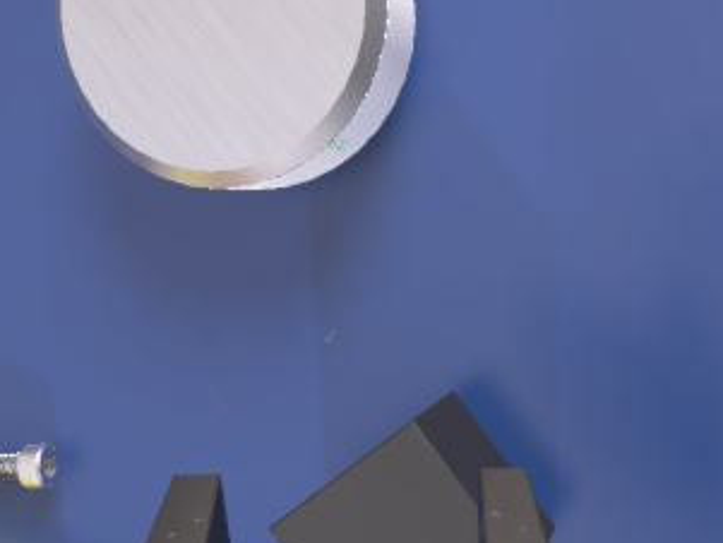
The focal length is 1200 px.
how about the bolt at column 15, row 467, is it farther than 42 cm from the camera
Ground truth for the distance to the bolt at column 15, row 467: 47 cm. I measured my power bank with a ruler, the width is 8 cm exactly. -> Yes.
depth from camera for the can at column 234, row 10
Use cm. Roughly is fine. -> ~40 cm.
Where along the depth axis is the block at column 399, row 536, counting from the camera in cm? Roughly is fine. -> ~38 cm.
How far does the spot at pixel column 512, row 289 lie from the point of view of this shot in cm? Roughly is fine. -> ~42 cm.
